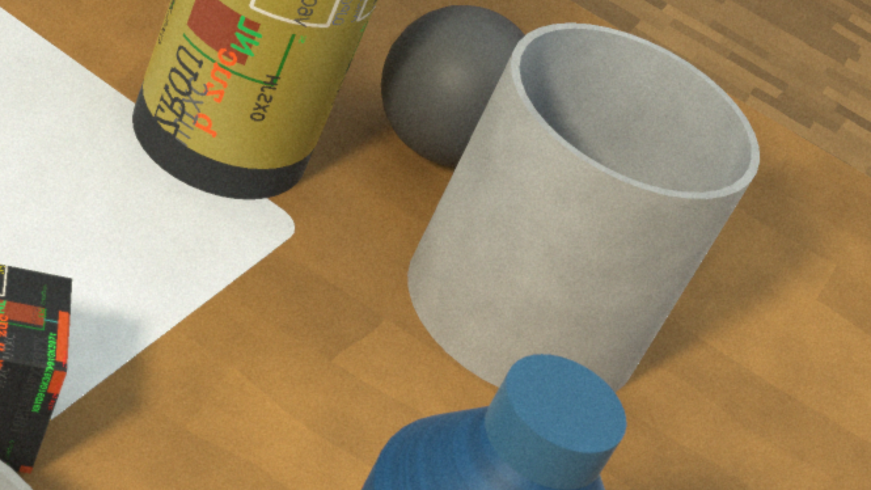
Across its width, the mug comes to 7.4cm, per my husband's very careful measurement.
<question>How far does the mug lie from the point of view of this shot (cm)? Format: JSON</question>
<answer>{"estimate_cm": 51.4}</answer>
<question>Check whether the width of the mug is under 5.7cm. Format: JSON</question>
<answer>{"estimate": false}</answer>
